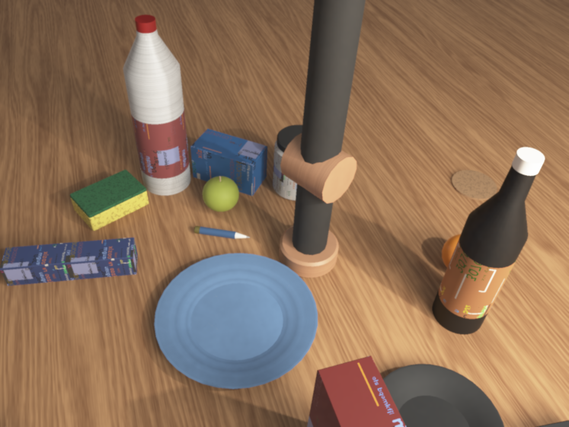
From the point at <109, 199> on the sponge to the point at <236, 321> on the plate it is 31.6cm.
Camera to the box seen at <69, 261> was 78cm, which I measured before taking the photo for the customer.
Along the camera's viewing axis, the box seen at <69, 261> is 78cm out.
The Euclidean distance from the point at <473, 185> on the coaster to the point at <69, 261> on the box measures 73.6cm.
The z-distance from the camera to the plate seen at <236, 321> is 76.1cm.
